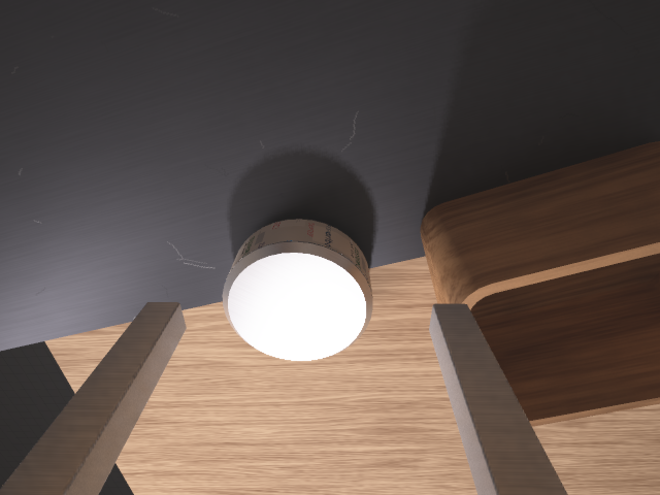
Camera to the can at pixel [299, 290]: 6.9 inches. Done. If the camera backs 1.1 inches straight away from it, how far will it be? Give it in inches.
8 inches
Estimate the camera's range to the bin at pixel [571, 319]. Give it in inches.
7.8 inches
